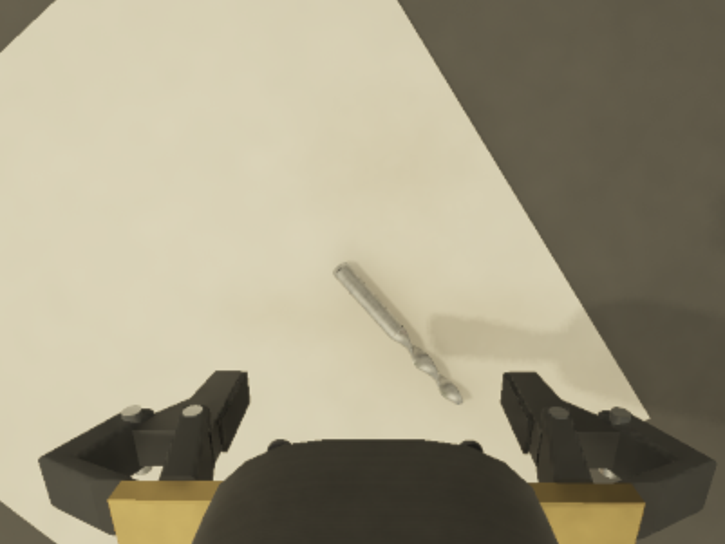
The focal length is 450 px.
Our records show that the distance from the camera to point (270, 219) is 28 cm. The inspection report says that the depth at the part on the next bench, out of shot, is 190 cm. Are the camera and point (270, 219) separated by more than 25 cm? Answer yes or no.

yes

